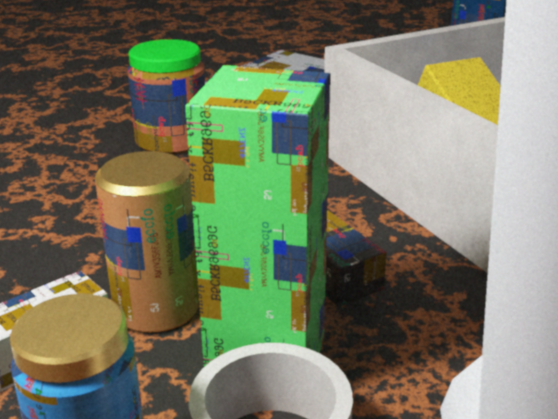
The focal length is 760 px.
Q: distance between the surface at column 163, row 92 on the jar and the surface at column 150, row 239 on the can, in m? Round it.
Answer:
0.32
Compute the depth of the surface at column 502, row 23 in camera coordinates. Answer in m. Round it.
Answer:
0.87
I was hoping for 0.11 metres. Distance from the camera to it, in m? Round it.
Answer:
0.87
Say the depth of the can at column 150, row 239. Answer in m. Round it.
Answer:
0.53
